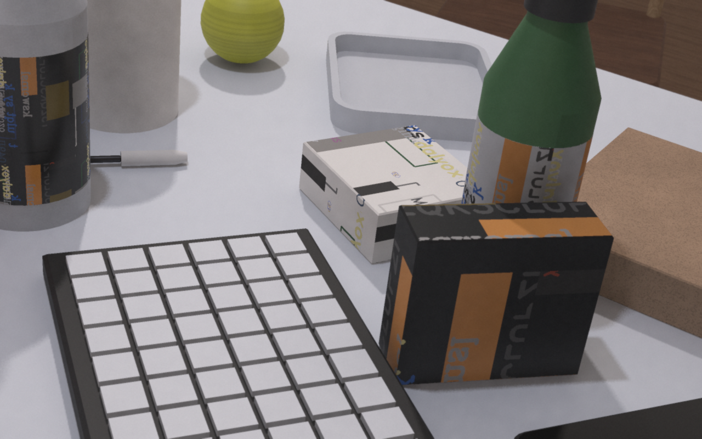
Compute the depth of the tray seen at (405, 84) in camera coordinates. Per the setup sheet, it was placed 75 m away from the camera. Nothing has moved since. It looks closer to 74.9 centimeters, so I'd double-check that 75 m.
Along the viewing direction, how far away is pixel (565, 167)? About 48 centimeters.
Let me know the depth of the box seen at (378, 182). About 57 centimeters.
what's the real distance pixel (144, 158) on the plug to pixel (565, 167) About 24.8 centimeters.
